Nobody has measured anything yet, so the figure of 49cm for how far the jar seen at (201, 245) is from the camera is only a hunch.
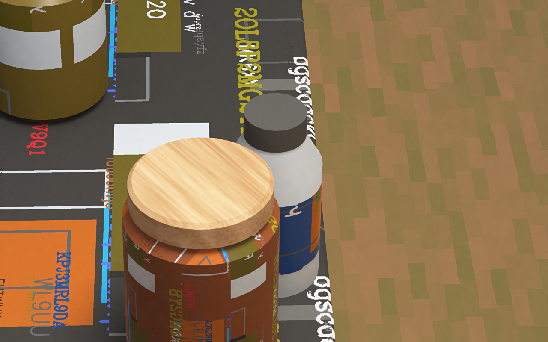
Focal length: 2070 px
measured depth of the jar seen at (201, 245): 90cm
